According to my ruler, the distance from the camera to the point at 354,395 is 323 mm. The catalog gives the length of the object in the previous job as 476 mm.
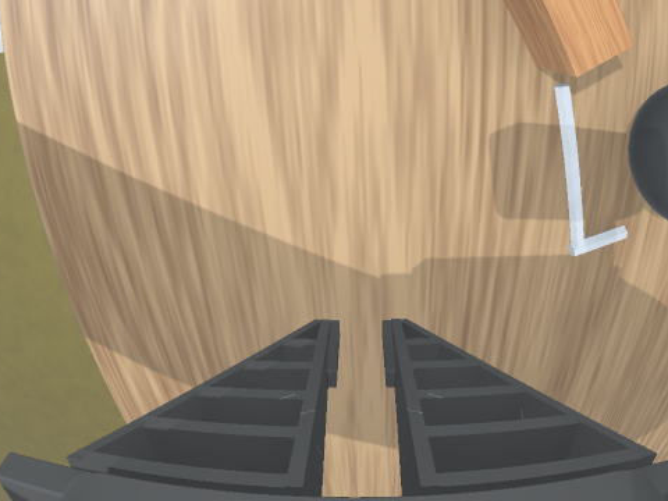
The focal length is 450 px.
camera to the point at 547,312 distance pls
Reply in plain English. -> It's 295 mm away.
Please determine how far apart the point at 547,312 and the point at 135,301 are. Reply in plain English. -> It comes to 282 mm.
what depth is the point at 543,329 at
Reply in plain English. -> 302 mm from the camera.
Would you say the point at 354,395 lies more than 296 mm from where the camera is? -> yes
